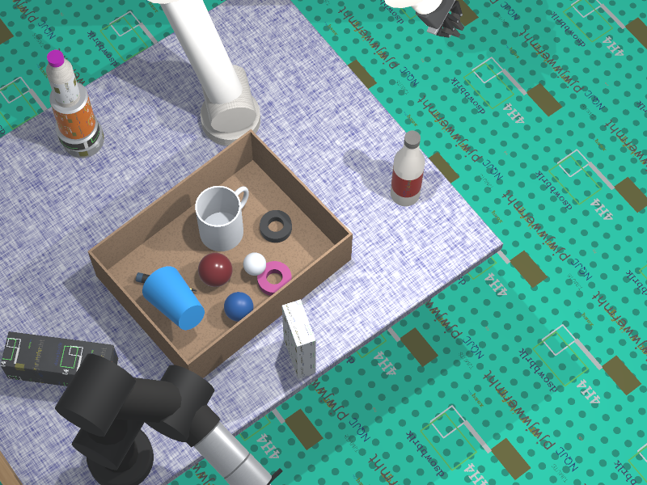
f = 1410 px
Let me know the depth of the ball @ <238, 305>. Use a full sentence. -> The ball @ <238, 305> is at a depth of 2.68m.
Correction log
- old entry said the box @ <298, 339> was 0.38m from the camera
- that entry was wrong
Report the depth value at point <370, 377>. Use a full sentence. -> Relative to the camera, point <370, 377> sits at a depth of 3.44m.
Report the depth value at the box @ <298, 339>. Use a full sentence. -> Relative to the camera, the box @ <298, 339> sits at a depth of 2.53m.
